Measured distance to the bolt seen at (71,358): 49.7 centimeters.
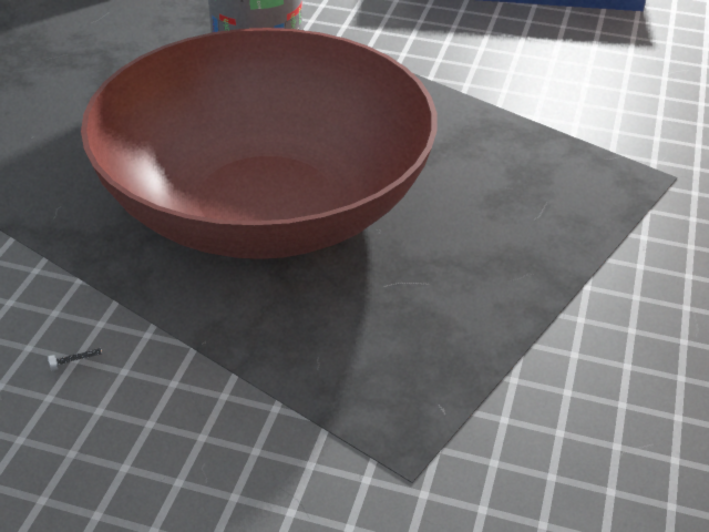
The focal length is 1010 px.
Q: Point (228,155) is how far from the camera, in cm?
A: 62.5
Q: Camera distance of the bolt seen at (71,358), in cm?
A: 49.7
